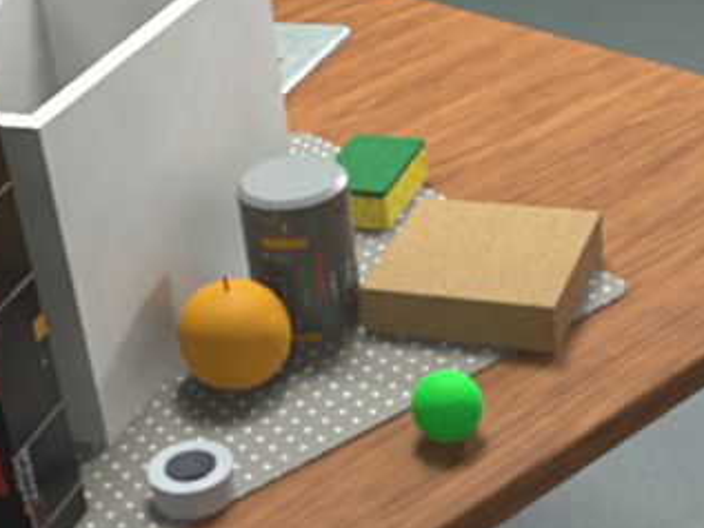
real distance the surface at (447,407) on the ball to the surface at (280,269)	16.4 centimetres
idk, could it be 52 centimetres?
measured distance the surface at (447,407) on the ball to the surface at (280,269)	16.4 centimetres
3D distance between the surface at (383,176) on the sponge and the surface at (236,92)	15.2 centimetres
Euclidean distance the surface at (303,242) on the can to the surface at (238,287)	5.2 centimetres
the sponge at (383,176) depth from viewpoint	118.5 centimetres
